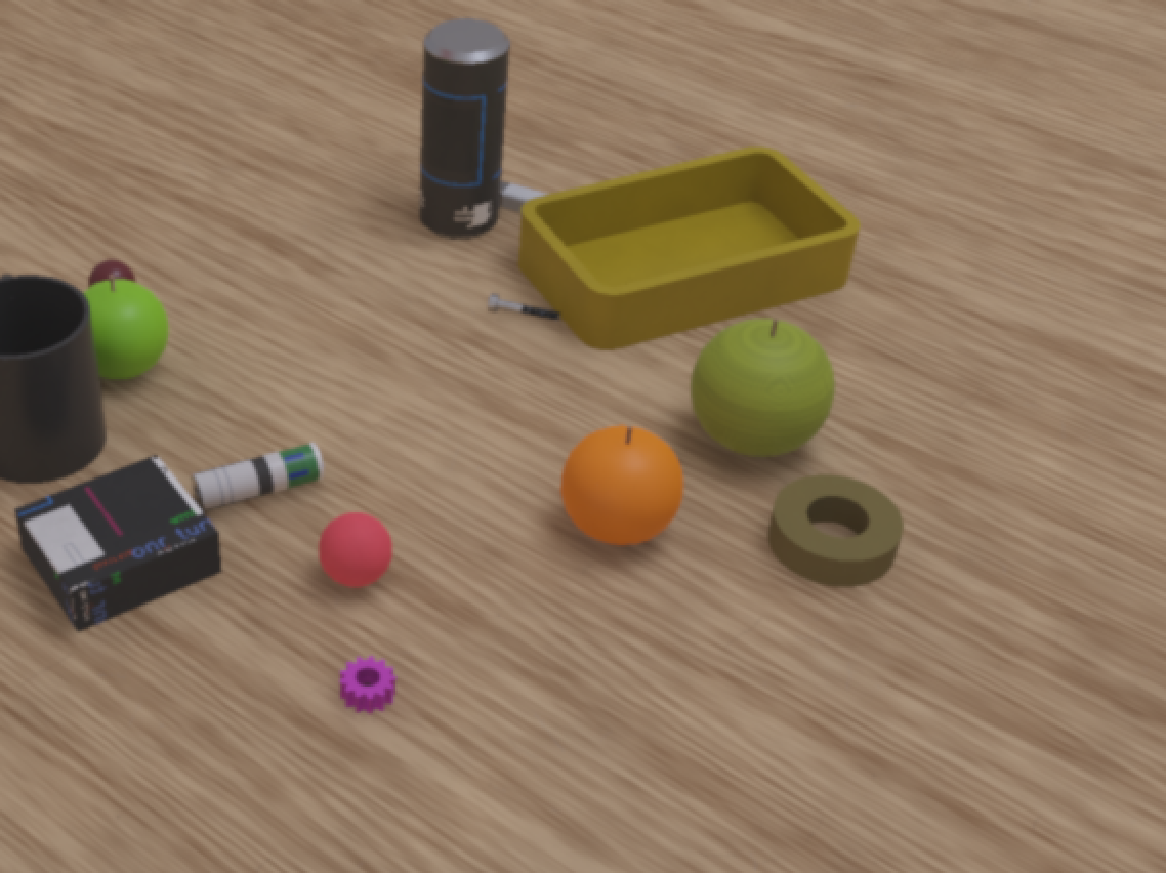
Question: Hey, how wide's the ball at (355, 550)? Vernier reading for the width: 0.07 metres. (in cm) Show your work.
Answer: Actual size = 7.0 cm (your figure)
So the width is 7.0 cm.
